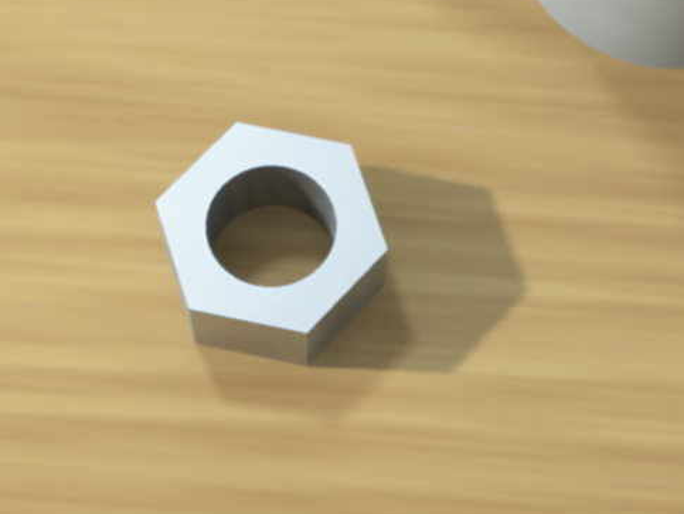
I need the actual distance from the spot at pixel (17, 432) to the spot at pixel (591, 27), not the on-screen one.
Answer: 139 mm
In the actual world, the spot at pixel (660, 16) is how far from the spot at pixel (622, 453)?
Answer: 85 mm
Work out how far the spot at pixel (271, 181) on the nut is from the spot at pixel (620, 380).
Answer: 77 mm
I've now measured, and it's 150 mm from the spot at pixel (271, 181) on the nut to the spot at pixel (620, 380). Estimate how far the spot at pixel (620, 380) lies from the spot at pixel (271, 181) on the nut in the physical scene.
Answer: 150 mm
